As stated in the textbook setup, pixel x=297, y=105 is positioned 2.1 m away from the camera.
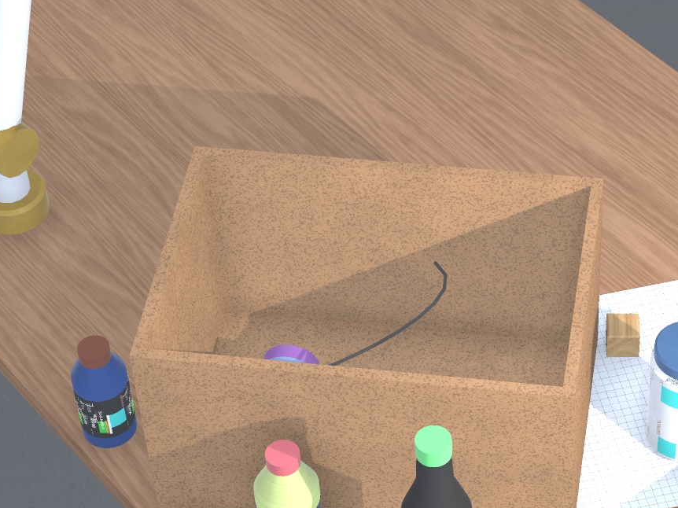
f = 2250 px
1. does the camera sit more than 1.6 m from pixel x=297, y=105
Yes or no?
yes
